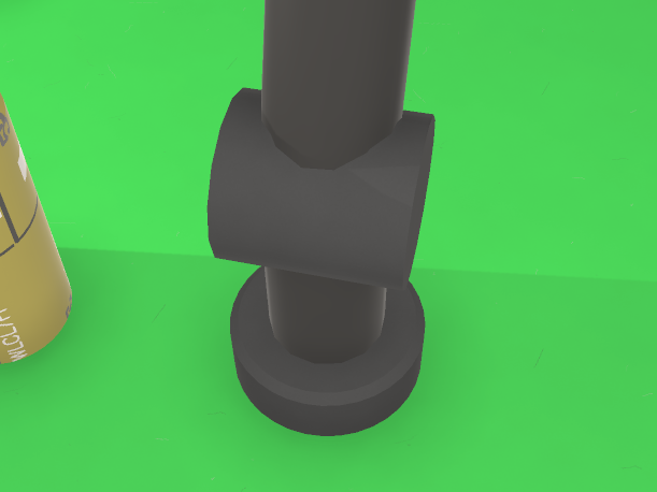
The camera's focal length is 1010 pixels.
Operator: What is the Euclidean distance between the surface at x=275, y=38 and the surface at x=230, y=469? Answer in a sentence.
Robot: Measured point to point, the surface at x=275, y=38 and the surface at x=230, y=469 are 0.198 m apart.
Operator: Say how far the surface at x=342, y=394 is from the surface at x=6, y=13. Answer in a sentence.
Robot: The surface at x=342, y=394 and the surface at x=6, y=13 are 0.365 m apart.
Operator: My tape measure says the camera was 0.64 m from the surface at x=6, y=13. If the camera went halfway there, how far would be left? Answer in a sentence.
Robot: Going by the figure you gave, it's 0.32 m.
